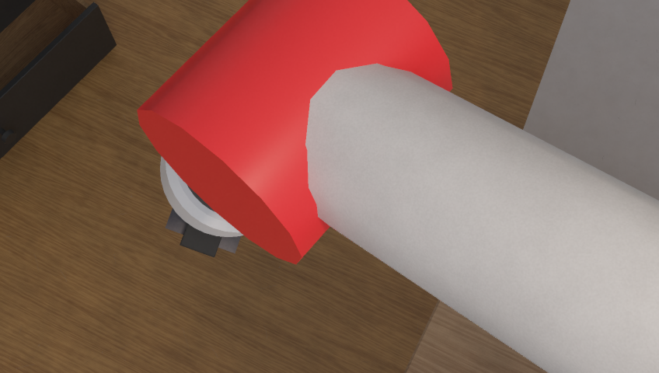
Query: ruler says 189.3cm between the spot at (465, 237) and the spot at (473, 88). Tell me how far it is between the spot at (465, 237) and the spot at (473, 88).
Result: 189.3cm
